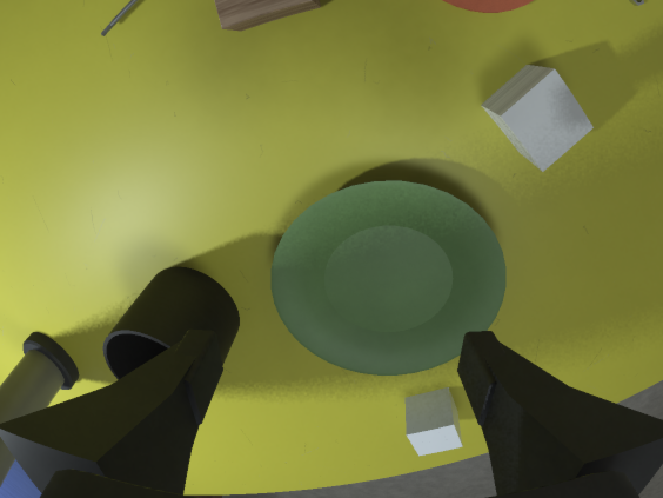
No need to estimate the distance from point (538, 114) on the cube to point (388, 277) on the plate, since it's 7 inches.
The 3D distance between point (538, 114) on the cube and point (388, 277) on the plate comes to 7 inches.
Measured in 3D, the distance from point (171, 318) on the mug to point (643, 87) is 17 inches.
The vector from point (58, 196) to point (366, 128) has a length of 13 inches.
